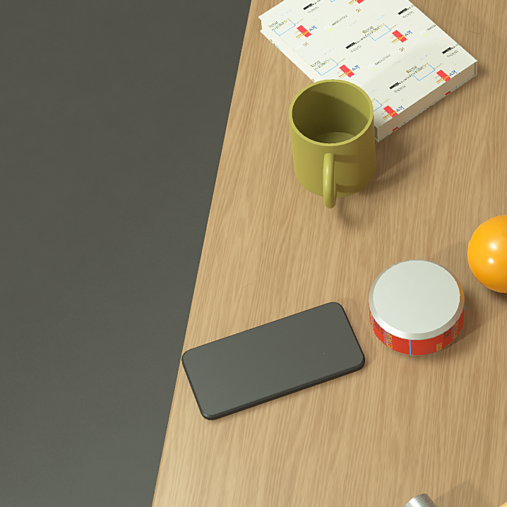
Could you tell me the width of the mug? I'd say 0.08m.
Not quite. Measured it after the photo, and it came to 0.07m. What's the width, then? 0.07m
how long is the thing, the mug 0.1m.
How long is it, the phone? 0.14m end to end.
